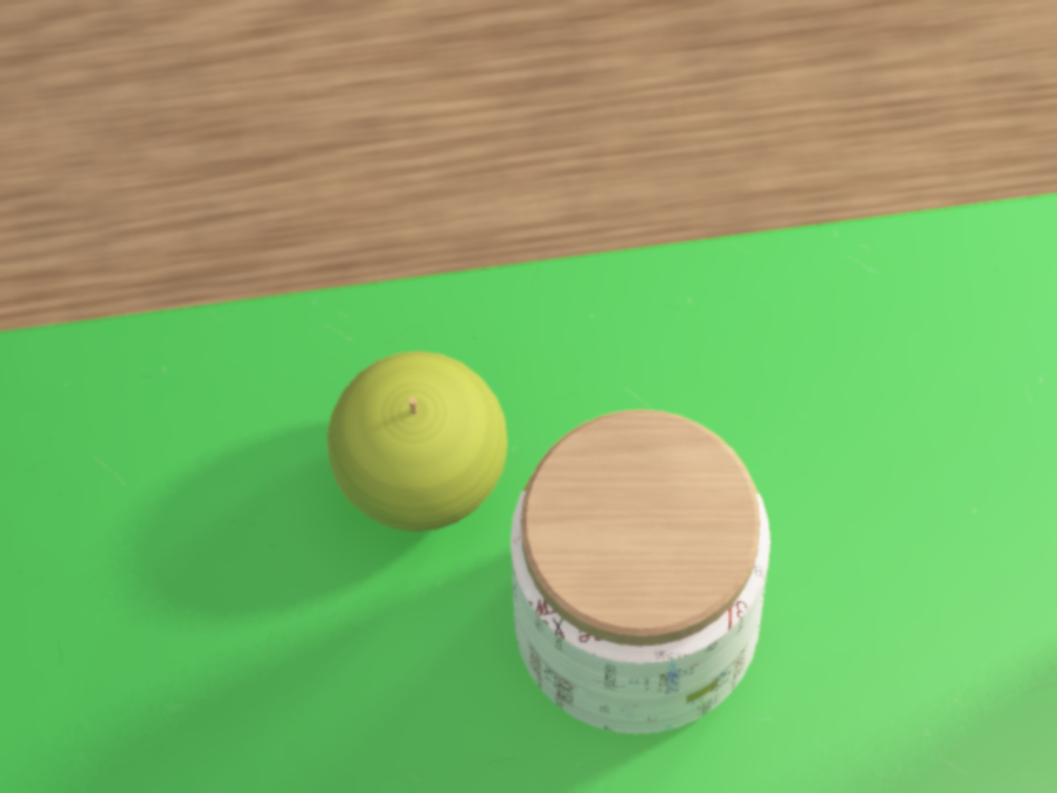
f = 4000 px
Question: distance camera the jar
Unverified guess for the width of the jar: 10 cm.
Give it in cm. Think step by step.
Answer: Real span ≈ 8.4 cm
Opposite edges: (512, 571), (765, 571)
Apparent span = 765 - 512 = 253 px
Depth = focal length * real span / apparent span = 4000 * 8.4 / 253 = 132.8 cm
